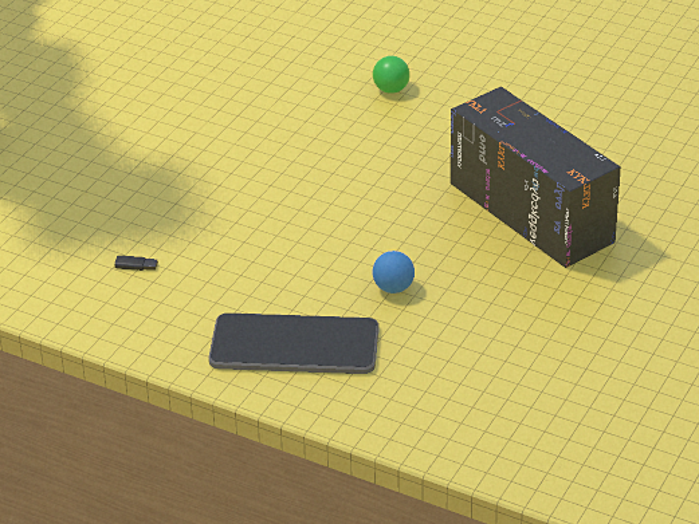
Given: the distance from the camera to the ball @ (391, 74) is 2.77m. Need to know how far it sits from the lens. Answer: 2.77m.
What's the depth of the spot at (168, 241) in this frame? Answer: That's 2.56m.
